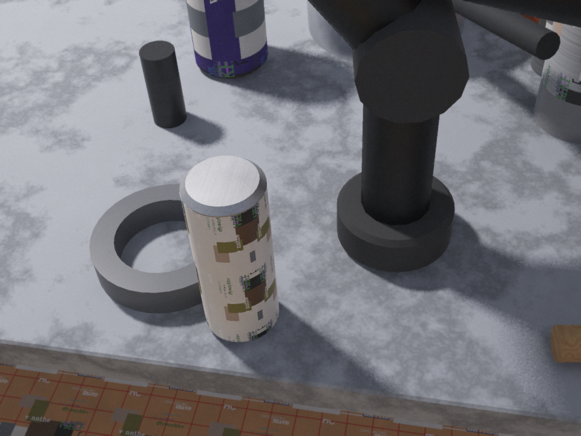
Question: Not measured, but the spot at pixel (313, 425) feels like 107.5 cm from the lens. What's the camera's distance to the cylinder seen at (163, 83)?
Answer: 68.2 cm.

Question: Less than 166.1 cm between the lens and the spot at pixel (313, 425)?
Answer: Yes.

